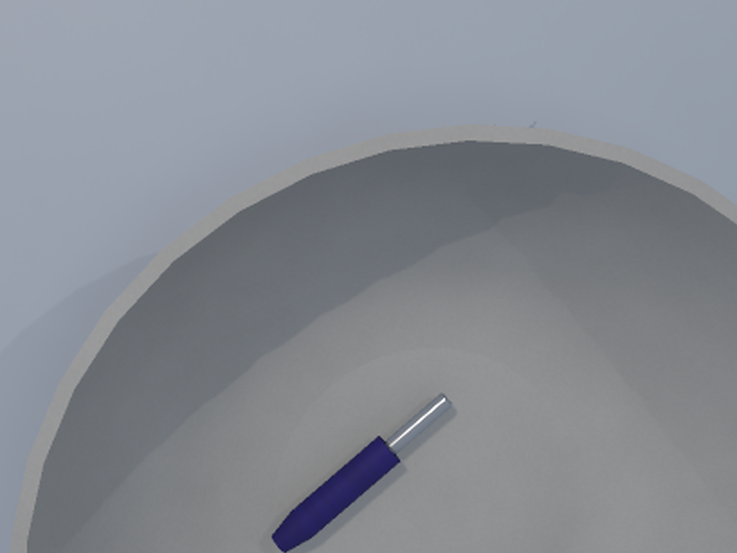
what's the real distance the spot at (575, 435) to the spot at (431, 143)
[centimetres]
About 9.7 centimeters
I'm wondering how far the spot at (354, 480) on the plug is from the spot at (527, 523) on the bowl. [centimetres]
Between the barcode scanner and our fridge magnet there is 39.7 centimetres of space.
About 4.6 centimeters
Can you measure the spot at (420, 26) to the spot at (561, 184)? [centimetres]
About 5.8 centimeters
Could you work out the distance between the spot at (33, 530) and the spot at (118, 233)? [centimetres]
About 7.4 centimeters
